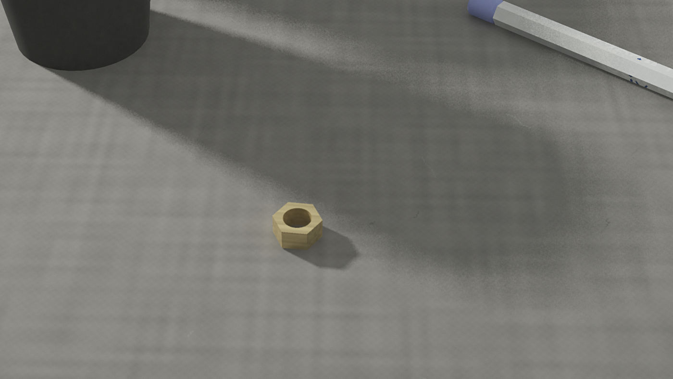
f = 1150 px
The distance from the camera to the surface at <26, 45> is 40 centimetres.
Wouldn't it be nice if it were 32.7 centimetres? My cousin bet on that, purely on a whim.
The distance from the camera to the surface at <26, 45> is 40 centimetres.
